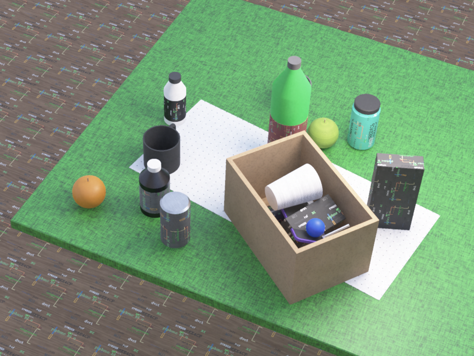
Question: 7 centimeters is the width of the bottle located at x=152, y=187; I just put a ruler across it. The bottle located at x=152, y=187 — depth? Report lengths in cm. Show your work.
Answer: Physical span ≈ 7.0 cm (as stated)
Edge pixels: (139, 188), (170, 188)
Span in the image = 170 - 139 = 31 px
Focal length ≈ 1030 px
Depth = focal length × physical span / span in the image = 1030 × 7.0 / 31 = 232.6 cm
